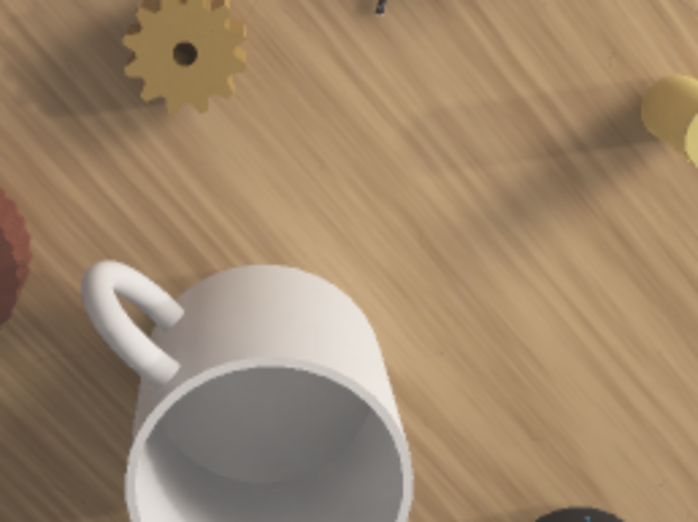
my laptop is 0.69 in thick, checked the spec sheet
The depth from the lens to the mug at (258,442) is 18.5 in.
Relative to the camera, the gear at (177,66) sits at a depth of 15.9 in.
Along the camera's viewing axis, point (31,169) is 17 in out.
